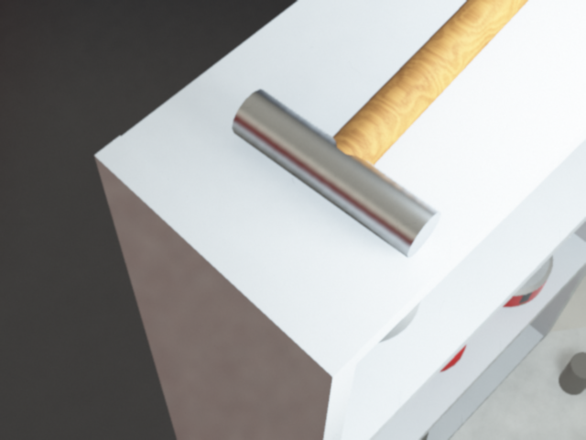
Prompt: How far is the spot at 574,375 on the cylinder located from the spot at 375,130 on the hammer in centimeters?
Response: 72 cm

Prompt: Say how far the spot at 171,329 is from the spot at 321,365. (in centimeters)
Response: 20.7 cm

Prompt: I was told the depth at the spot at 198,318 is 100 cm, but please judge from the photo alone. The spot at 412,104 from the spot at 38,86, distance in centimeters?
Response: 186.7 cm

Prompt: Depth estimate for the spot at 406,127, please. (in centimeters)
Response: 49.7 cm

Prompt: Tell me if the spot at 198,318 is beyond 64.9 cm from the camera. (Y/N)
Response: N

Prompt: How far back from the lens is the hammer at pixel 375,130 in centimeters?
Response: 48.4 cm

